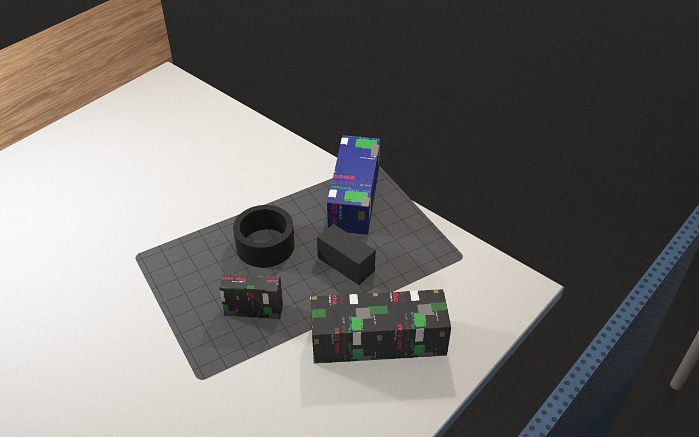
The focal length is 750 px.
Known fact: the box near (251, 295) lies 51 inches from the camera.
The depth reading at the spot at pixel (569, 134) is 121 inches.
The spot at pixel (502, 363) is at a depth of 51.1 inches.
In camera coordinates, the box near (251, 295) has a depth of 51 inches.
